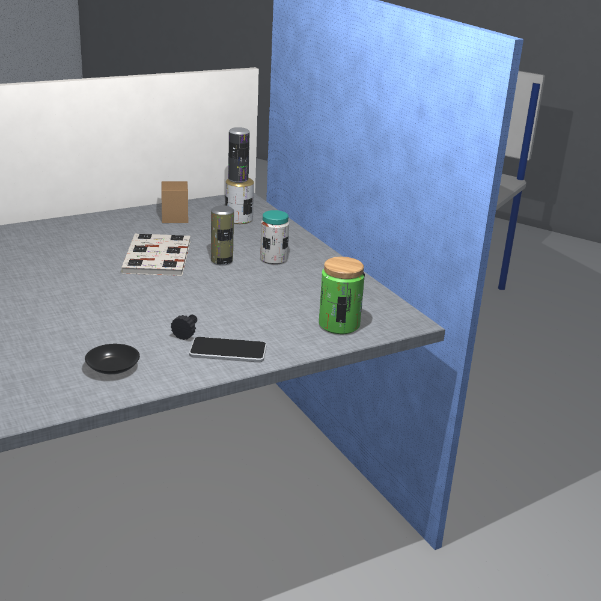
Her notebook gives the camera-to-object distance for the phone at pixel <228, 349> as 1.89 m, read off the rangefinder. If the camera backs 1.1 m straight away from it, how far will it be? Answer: 2.99 m.
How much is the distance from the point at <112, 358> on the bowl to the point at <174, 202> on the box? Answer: 0.79 m.
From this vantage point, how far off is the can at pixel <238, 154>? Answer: 2.48 m.
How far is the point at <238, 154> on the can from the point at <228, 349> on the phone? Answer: 0.79 m.
